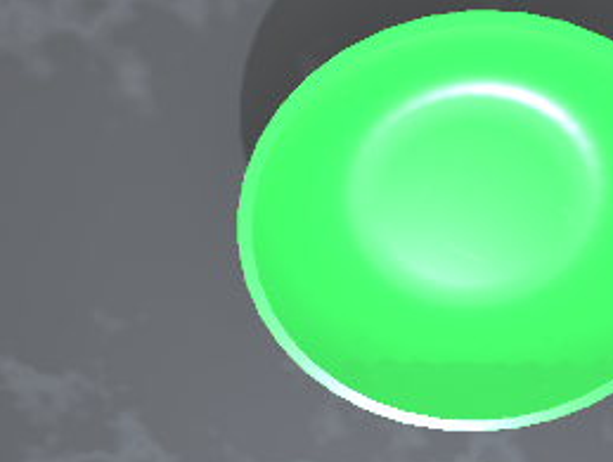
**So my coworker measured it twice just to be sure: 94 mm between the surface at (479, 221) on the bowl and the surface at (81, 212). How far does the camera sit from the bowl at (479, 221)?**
The depth is 239 mm.

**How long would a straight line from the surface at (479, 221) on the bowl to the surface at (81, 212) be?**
It comes to 94 mm.

